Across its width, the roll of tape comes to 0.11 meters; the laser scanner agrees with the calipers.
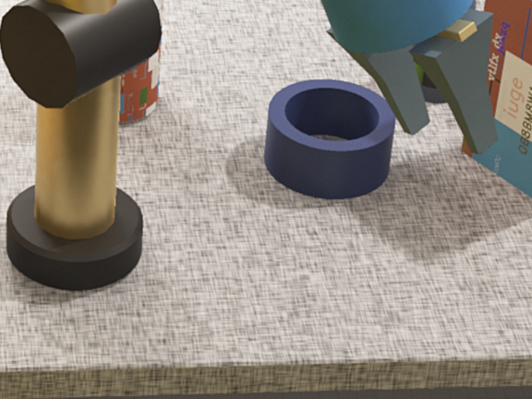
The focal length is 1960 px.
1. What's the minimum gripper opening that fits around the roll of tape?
0.11 meters
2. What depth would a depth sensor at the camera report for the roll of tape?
1.7 meters
